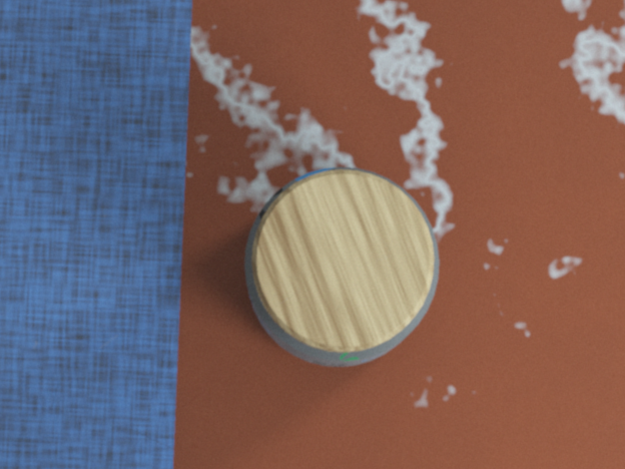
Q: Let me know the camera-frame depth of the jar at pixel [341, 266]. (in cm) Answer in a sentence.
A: In camera coordinates, the jar at pixel [341, 266] has a depth of 95.5 cm.
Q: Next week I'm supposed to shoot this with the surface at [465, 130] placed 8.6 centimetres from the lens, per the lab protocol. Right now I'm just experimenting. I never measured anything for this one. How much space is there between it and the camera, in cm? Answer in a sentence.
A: The distance from the camera to the surface at [465, 130] is 105.9 cm.
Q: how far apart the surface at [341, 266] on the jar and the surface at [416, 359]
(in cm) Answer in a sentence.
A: The segment joining the surface at [341, 266] on the jar and the surface at [416, 359] has a length of 10.9 cm.
